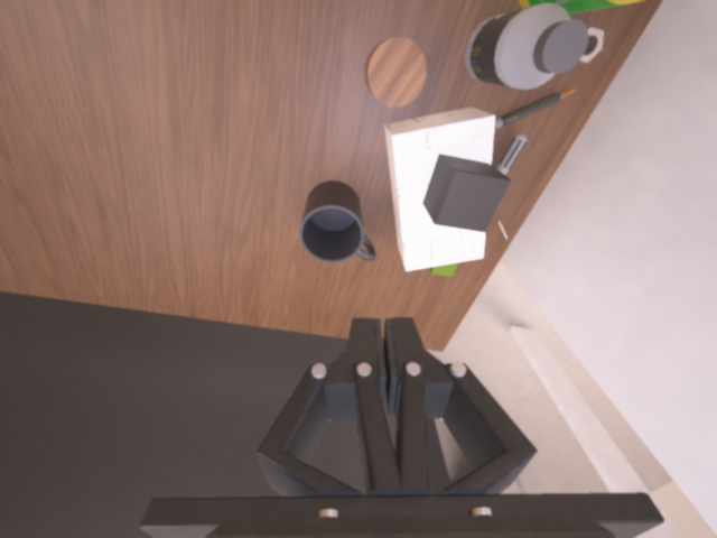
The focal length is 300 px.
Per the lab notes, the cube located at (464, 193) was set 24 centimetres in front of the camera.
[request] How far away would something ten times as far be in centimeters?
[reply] 240
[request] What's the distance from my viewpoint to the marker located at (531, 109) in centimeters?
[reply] 29.4
